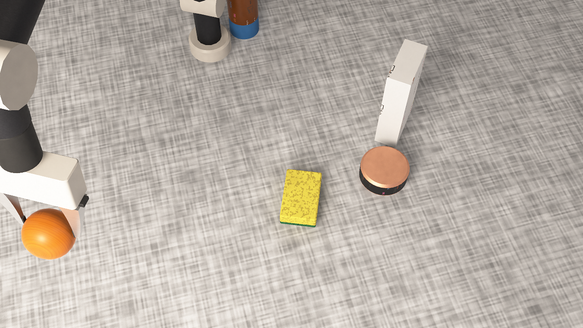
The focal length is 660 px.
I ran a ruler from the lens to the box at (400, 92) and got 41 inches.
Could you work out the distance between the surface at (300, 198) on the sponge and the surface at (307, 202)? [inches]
Around 0.5 inches
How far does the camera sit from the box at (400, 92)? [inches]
41 inches
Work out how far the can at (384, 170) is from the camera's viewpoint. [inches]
Around 43.5 inches
